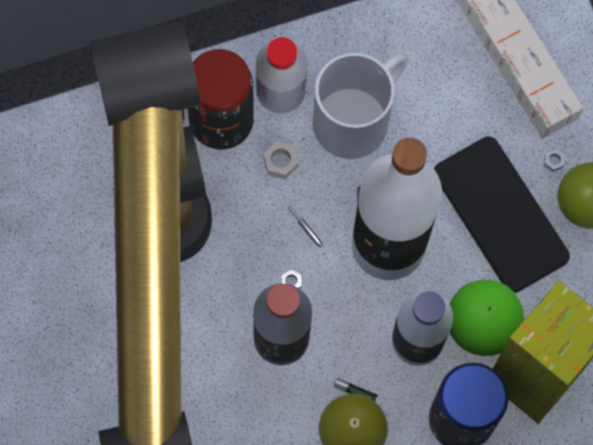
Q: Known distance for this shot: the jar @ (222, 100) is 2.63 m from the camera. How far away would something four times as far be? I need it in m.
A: 10.52 m
